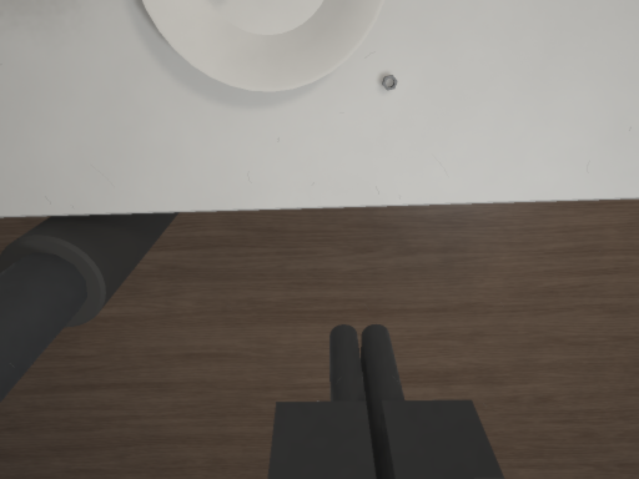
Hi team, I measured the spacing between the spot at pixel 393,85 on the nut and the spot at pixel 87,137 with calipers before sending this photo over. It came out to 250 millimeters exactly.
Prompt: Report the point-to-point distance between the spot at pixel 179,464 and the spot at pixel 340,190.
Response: About 1416 millimeters.

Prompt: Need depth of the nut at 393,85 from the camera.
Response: About 342 millimeters.

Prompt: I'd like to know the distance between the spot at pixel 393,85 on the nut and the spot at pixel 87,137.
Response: 250 millimeters.

